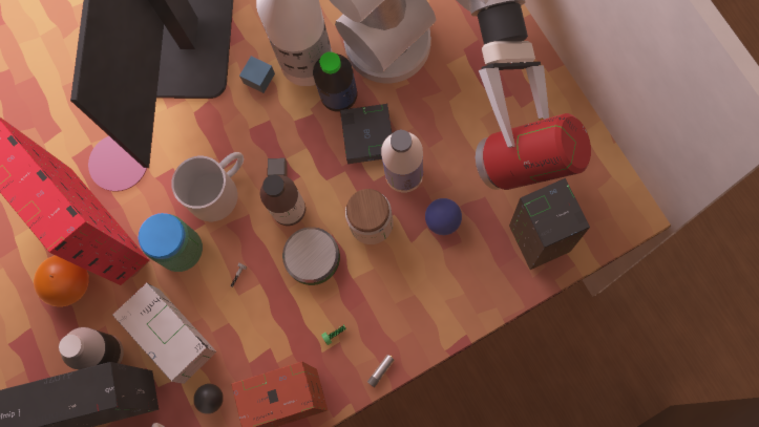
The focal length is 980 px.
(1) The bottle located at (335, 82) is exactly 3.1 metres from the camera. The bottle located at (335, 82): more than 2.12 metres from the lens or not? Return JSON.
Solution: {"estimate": true}
